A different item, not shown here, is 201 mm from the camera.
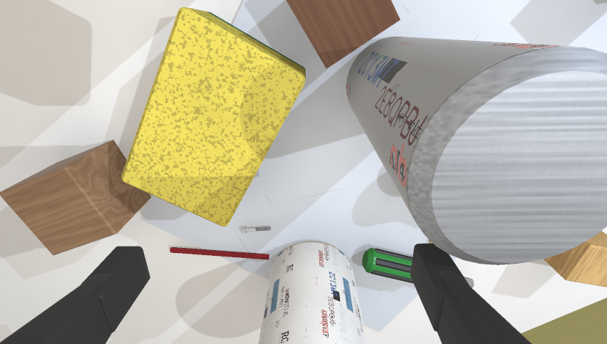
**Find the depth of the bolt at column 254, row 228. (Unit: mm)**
229 mm

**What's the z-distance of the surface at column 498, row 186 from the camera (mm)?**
67 mm

